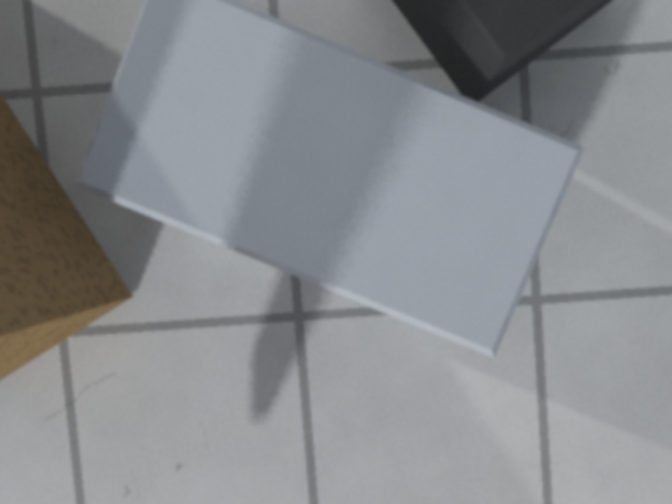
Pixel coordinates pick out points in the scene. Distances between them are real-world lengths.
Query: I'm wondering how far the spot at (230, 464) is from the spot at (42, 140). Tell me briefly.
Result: Around 0.089 m, point to point.
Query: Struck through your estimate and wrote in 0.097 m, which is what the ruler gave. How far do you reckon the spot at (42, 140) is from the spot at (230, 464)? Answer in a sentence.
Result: It comes to 0.097 m.
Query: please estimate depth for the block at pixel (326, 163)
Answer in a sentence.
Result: The depth is 0.115 m.
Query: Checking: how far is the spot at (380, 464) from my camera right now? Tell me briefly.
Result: 0.15 m.
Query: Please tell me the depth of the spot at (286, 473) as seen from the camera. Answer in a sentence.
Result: The depth is 0.153 m.
